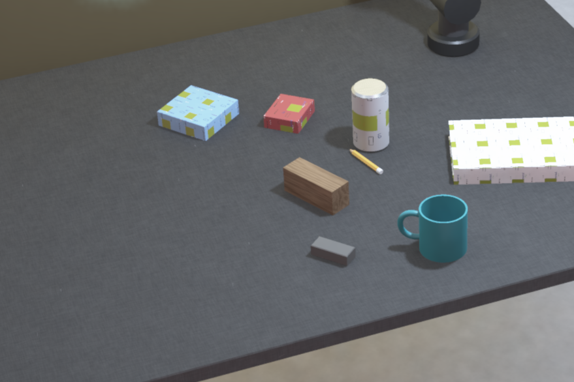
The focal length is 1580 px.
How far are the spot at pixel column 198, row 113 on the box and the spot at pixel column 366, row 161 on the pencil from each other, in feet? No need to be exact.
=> ~1 foot
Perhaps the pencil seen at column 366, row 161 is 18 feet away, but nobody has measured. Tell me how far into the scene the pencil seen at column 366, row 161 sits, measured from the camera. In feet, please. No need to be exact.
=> ~9 feet
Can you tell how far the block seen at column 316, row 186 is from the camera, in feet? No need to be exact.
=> ~9 feet
